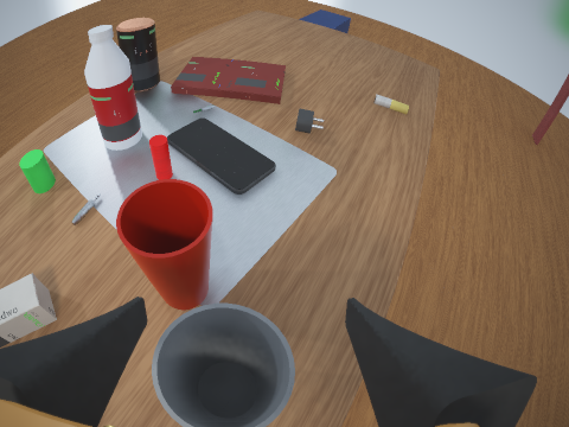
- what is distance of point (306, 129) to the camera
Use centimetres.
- Around 45.5 centimetres.
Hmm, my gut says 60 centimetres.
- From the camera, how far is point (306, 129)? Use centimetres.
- Around 45.5 centimetres.
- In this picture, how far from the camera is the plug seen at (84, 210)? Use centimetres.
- Around 31.8 centimetres.
